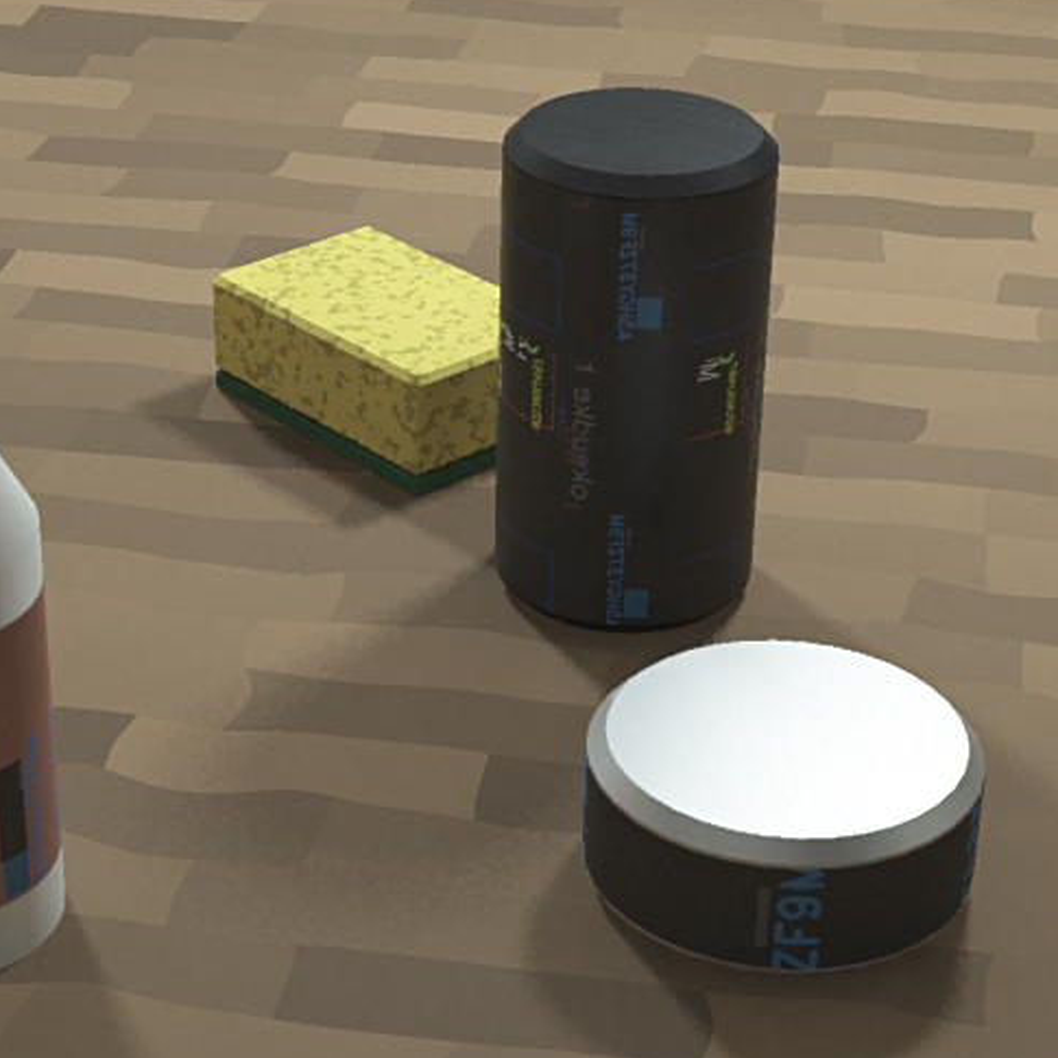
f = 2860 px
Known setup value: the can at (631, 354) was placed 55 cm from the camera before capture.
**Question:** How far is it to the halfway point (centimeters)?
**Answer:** 27.5 centimeters.

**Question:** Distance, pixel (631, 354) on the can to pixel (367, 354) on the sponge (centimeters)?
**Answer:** 9.8 centimeters.

